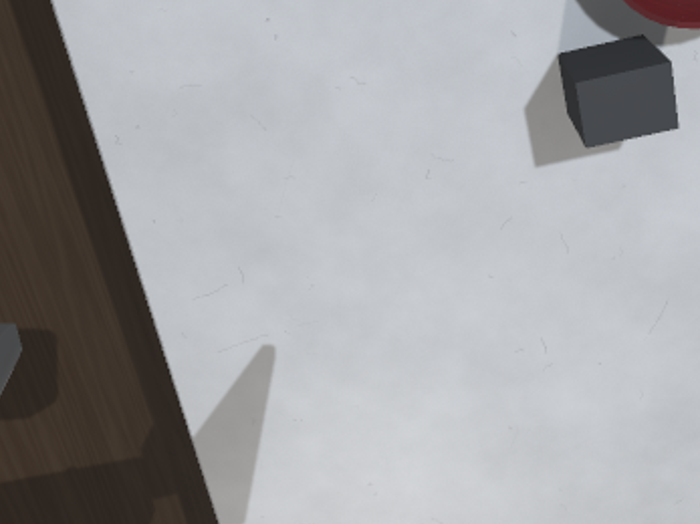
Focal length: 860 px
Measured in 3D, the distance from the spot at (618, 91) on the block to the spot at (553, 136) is 6.5 cm.
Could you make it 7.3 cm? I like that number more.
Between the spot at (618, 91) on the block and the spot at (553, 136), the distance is 6.5 cm.
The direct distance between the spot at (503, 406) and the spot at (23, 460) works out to 30.6 cm.
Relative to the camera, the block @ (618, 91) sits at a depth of 36.9 cm.
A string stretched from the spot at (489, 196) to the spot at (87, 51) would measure 21.4 cm.
